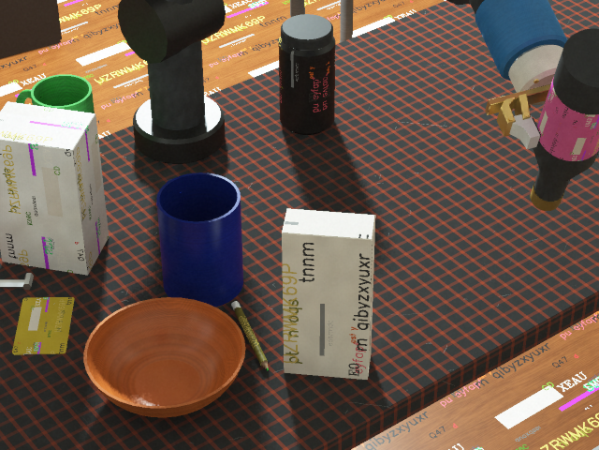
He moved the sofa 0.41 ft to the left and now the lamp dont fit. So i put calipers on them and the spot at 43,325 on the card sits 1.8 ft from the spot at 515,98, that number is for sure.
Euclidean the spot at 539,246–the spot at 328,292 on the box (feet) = 1.1
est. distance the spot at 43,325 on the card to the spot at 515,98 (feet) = 1.8
